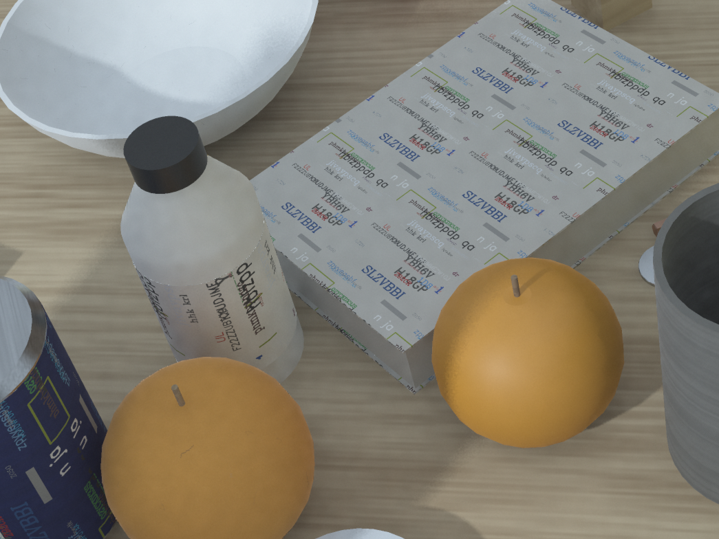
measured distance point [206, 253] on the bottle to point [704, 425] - 7.9 in
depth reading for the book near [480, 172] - 27.6 in
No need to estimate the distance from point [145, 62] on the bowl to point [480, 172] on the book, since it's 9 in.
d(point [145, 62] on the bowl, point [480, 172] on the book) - 9 in
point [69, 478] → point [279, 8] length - 12.3 in
